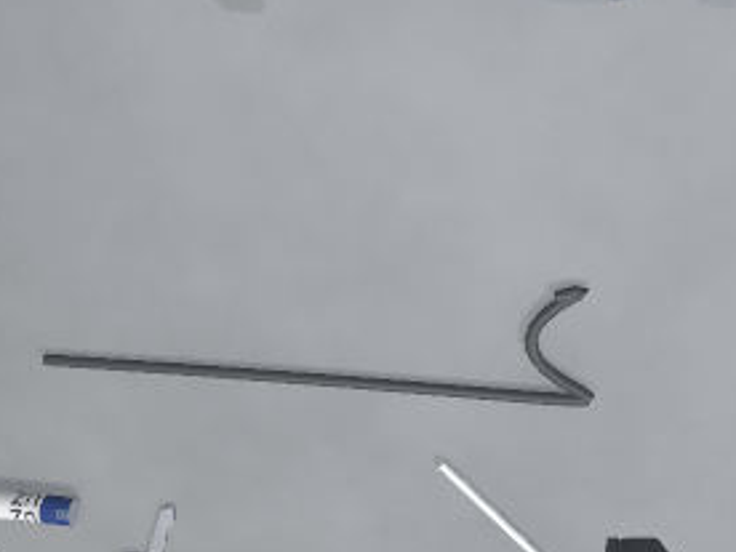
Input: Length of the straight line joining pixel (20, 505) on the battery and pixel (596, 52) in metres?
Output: about 0.255m
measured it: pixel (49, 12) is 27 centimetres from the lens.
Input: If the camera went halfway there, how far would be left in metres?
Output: 0.135m
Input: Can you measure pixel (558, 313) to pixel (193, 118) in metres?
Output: about 0.127m
